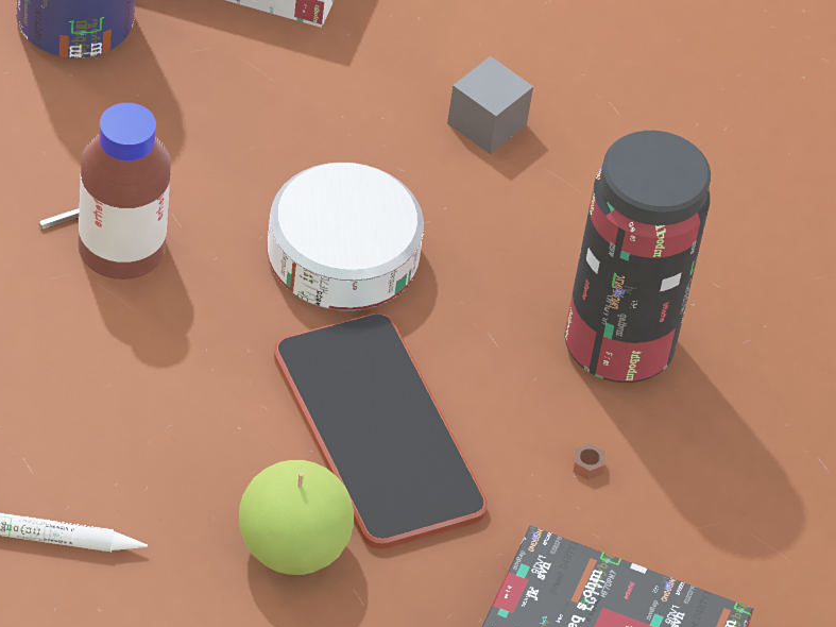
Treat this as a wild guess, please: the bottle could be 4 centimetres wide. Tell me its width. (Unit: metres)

0.05

